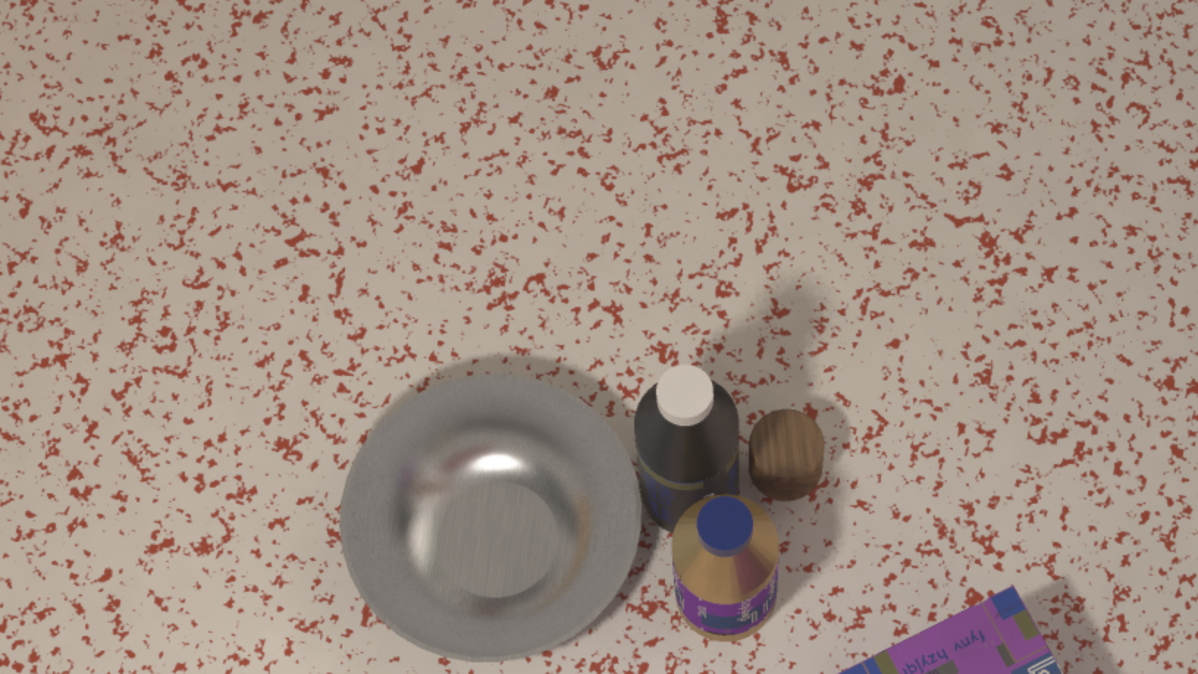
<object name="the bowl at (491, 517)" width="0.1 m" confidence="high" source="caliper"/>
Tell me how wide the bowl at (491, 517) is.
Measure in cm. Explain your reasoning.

Actual size = 10.0 cm (as stated)
So the width is 10.0 cm.
